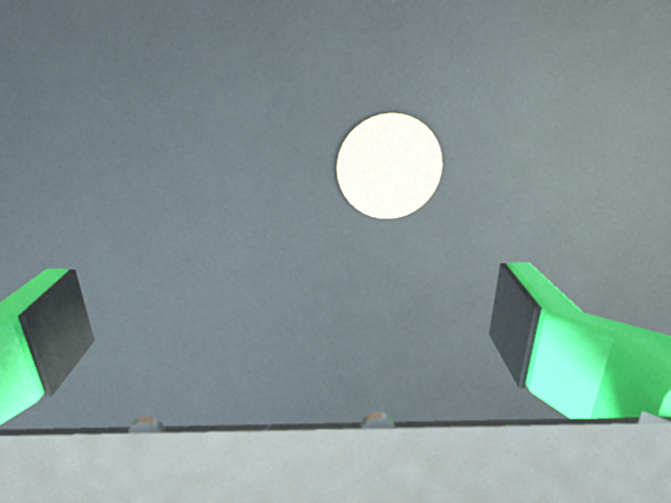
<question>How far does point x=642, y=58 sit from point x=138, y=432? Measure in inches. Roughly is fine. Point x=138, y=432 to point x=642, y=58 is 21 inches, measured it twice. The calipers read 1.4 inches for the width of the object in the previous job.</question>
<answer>21 inches</answer>
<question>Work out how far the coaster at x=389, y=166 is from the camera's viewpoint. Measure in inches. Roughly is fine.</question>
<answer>18 inches</answer>
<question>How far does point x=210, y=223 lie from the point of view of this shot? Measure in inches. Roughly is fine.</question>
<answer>19 inches</answer>
